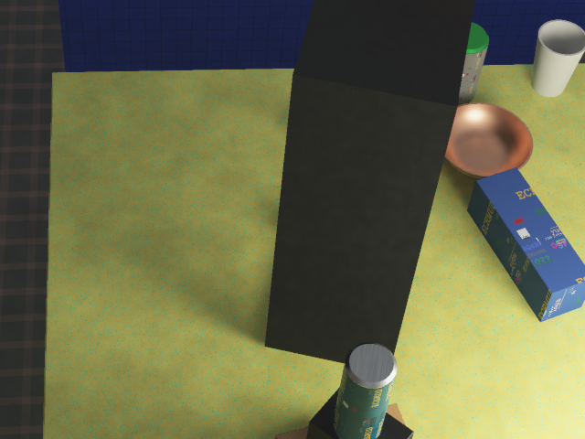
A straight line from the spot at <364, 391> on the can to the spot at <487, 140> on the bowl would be 0.73 m long.
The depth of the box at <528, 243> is 1.75 m.
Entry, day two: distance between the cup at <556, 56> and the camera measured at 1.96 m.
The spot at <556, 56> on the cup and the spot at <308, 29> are 0.71 m apart.
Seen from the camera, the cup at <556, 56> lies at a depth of 1.96 m.
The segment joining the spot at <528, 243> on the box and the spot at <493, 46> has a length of 0.88 m.
